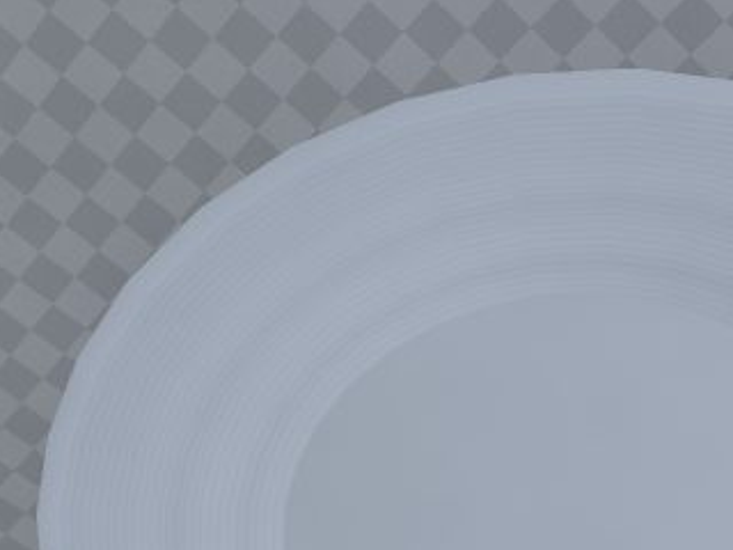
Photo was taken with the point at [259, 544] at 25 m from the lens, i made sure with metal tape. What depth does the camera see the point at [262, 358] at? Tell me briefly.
22 centimeters from the camera.
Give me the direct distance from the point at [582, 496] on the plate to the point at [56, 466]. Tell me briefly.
Estimated: 11 centimeters.
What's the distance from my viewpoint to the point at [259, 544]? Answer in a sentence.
Roughly 25 centimeters. The 25 m figure must have the wrong number or unit.
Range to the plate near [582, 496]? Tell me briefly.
24 centimeters or so.
